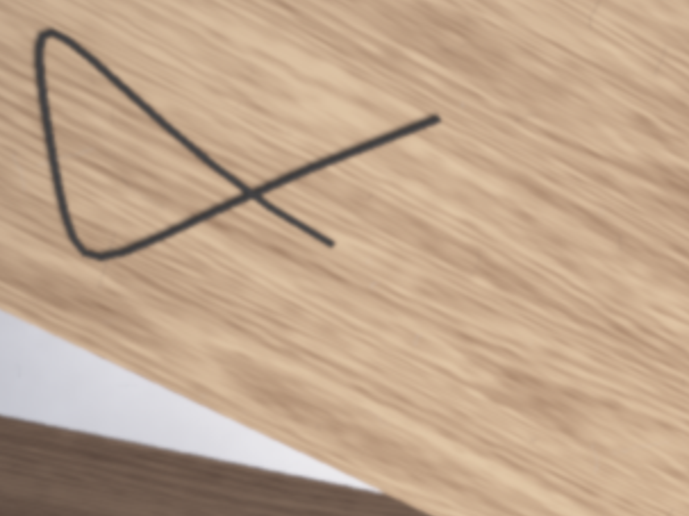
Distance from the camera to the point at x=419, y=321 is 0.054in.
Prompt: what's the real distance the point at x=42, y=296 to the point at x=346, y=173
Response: Approximately 5.5in

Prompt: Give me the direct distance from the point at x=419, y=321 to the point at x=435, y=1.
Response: Approximately 5.2in

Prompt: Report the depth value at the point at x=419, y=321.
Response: Roughly 14.8in. The 0.054in figure must have the wrong number or unit.

